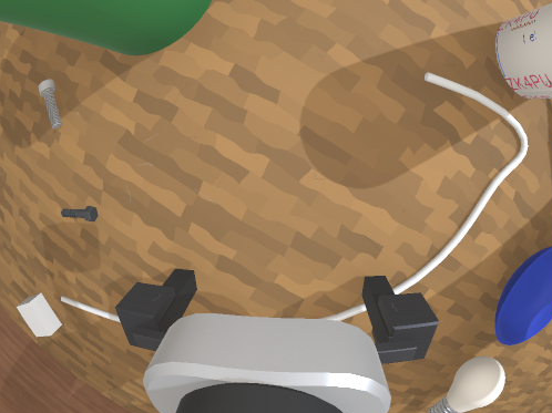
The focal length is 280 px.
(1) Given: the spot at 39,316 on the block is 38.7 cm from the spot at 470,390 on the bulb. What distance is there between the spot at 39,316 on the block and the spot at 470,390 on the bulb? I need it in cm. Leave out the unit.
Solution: 38.7
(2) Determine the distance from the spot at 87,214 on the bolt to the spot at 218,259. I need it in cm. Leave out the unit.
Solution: 9.4
